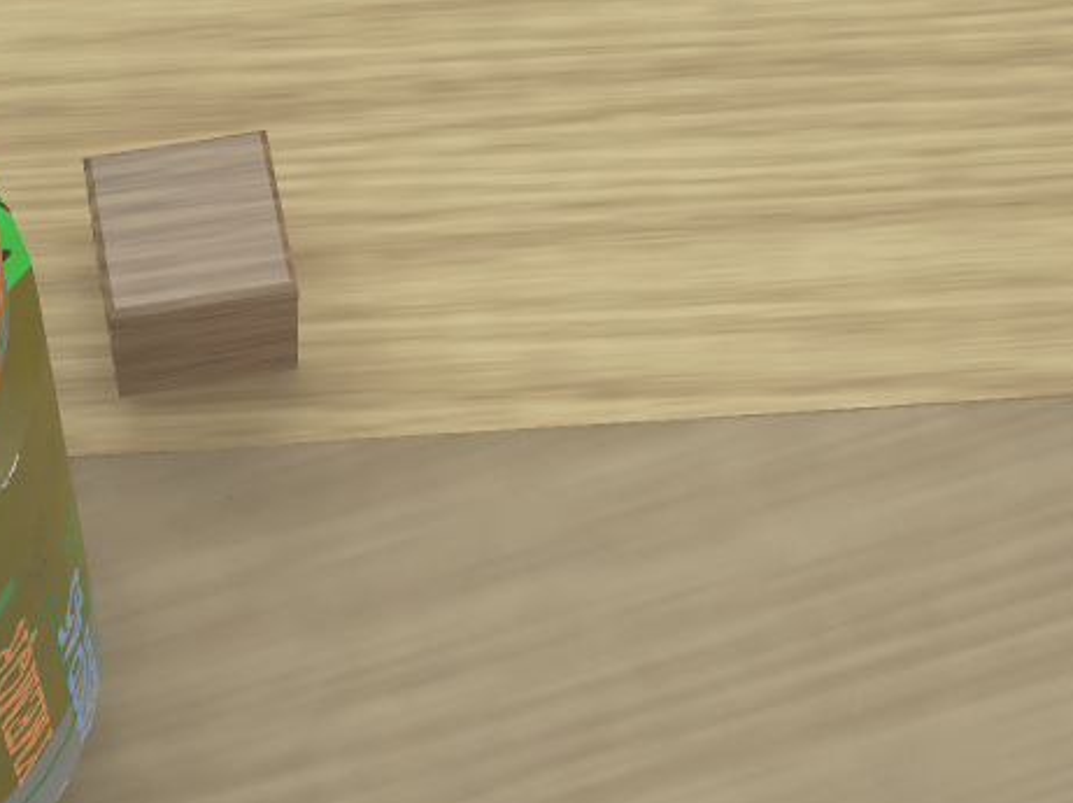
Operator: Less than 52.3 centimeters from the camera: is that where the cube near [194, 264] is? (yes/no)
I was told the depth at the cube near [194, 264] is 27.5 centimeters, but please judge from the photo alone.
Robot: yes
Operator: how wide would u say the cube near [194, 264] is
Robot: Width-wise, the cube near [194, 264] comes in at 2.9 centimeters.
